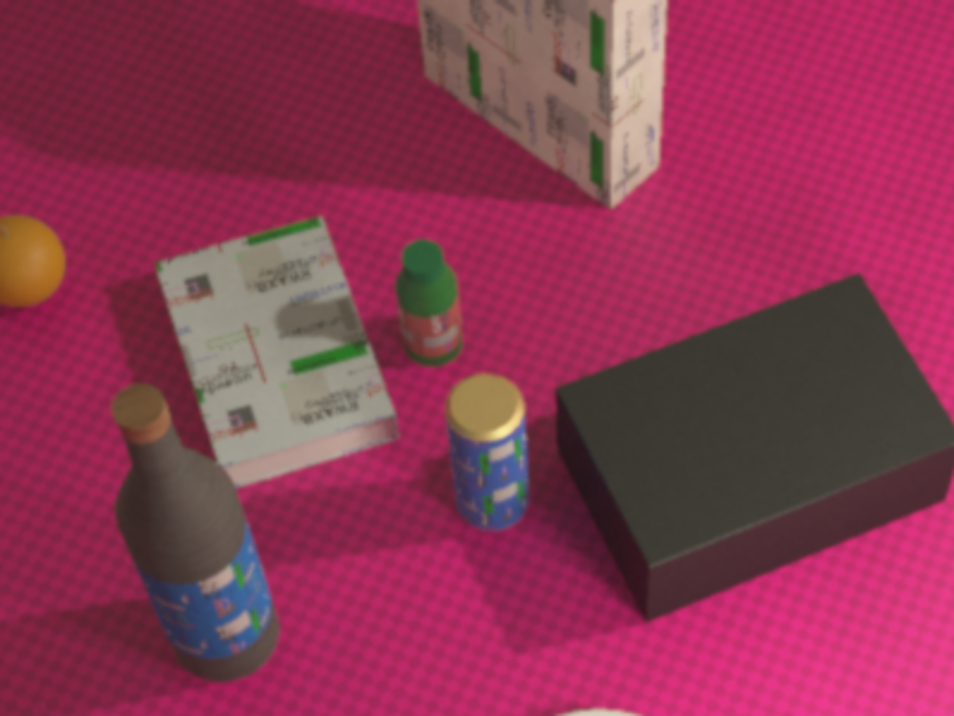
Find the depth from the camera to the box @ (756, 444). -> 1.36 meters.
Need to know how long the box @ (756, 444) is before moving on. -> 0.26 meters.
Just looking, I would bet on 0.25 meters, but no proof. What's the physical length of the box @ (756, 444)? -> 0.26 meters.
